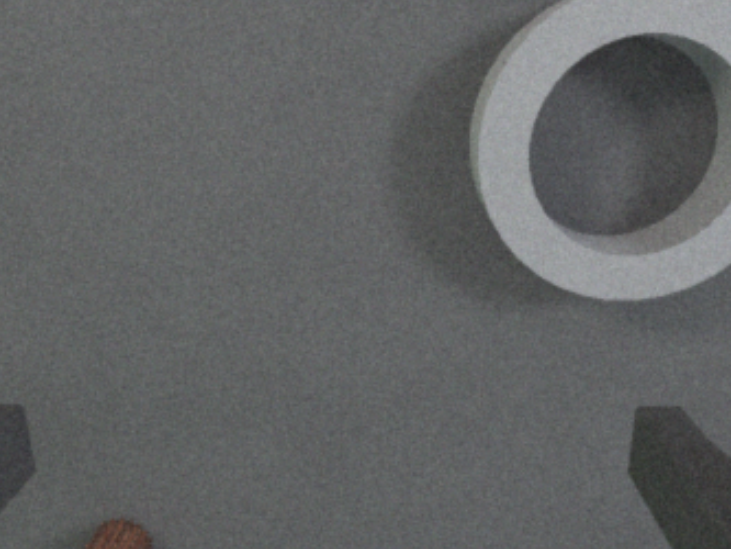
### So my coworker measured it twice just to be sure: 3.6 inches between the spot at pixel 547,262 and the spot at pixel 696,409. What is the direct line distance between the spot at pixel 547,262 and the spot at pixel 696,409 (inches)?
The straight-line distance between the spot at pixel 547,262 and the spot at pixel 696,409 is 3.6 inches.

